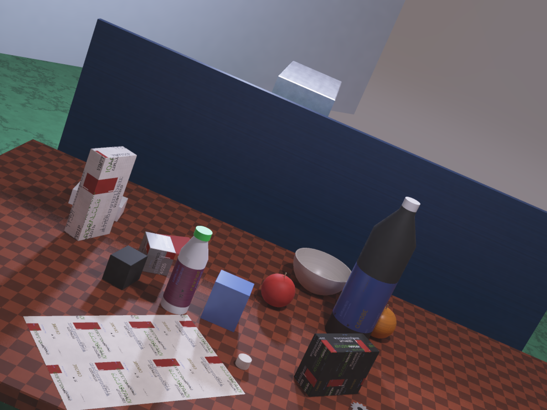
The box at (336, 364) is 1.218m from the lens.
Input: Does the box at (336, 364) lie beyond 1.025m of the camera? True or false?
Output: True
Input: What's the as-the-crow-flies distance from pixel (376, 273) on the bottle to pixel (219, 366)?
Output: Approximately 0.354m
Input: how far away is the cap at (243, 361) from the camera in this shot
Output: Approximately 1.219m
